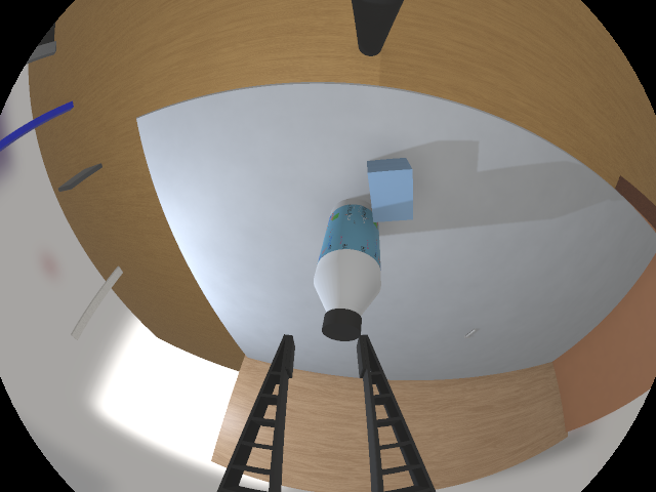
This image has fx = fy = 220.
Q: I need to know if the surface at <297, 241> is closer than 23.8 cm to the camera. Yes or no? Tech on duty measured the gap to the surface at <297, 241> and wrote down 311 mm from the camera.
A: no
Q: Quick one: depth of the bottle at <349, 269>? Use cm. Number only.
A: 17.1
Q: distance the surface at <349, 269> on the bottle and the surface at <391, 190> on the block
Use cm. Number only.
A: 9
